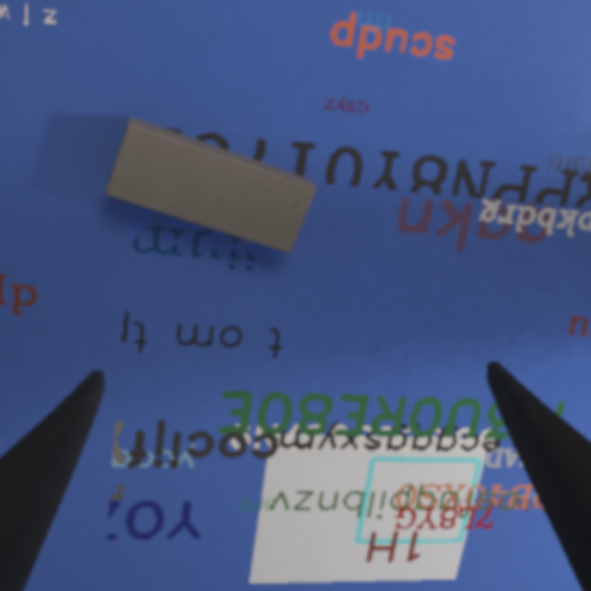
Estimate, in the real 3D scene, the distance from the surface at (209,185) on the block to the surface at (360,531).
25.1 centimeters

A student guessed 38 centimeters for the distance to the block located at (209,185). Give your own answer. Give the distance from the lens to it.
34.7 centimeters

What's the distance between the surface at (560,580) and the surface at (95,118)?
43.3 centimeters

